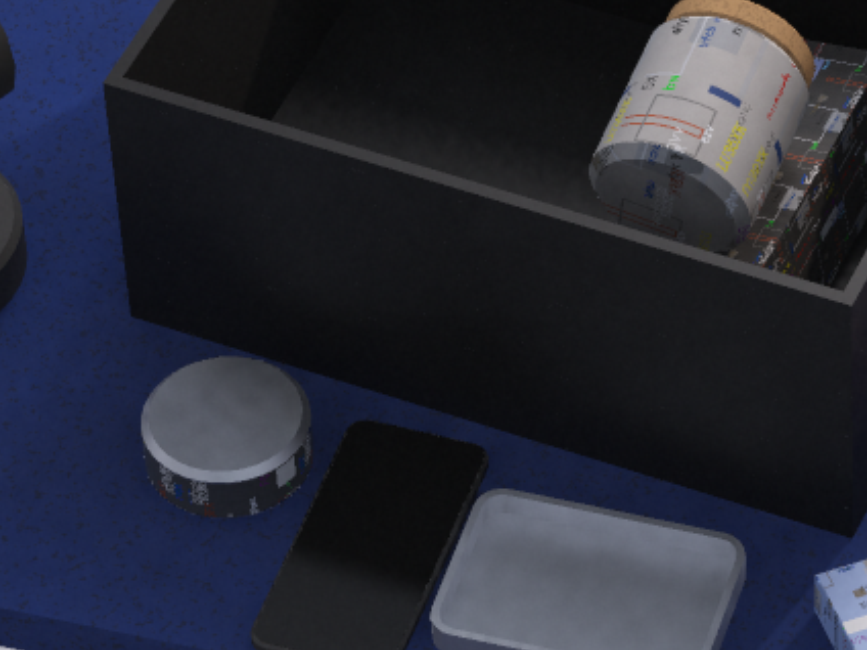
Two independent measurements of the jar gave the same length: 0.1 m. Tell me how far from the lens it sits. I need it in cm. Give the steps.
Real span ≈ 10.0 cm (your figure)
Endpoints: (652, 234), (758, 6)
Span in pixels = √((758 − 652)² + (234 − 6)²) = 251 px
Focal length ≈ 6570 px
Depth = focal length × real span ÷ span in pixels = 6570 × 10.0 ÷ 251 = 261.8 cm
